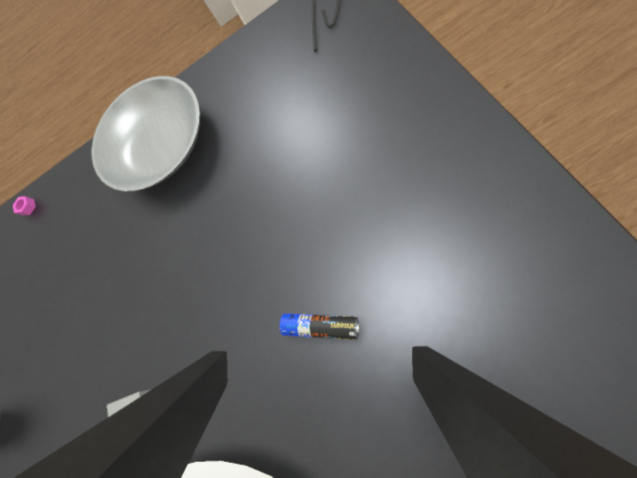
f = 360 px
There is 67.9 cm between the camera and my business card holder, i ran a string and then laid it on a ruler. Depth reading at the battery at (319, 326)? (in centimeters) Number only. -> 22.8
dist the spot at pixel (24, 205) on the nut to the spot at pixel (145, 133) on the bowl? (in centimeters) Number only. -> 14
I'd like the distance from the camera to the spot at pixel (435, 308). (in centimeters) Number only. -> 22.5
